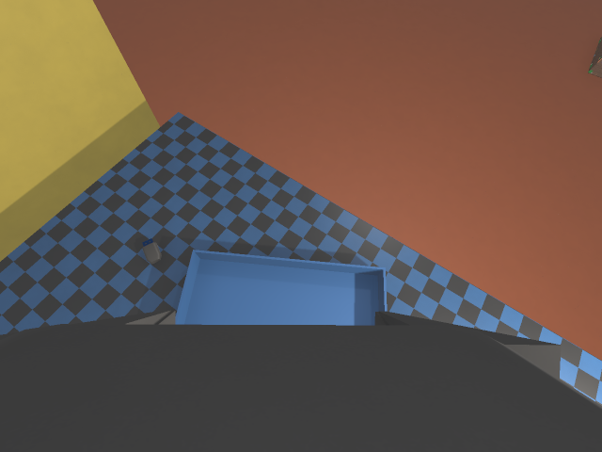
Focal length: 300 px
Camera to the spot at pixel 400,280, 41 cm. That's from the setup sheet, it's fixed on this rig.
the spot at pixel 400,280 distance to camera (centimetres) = 41
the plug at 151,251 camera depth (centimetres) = 40.5
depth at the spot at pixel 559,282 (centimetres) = 117.8
